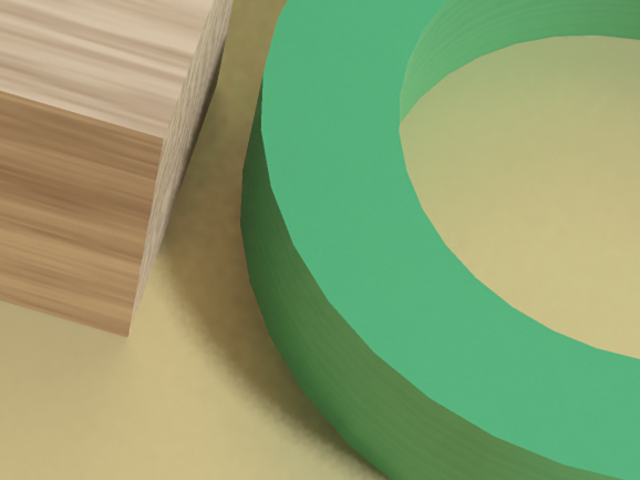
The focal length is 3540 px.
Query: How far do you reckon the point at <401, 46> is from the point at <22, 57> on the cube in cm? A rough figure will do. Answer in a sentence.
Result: Measured point to point, the point at <22, 57> on the cube and the point at <401, 46> are 7 centimeters apart.
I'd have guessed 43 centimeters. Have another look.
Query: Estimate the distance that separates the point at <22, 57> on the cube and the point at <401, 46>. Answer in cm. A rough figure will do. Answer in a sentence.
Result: A straight line from the point at <22, 57> on the cube to the point at <401, 46> would be 7 centimeters long.
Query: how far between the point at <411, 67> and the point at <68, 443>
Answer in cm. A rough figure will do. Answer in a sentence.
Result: Measured point to point, the point at <411, 67> and the point at <68, 443> are 8 centimeters apart.
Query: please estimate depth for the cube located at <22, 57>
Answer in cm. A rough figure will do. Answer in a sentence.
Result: Along the camera's viewing axis, the cube located at <22, 57> is 47 centimeters out.
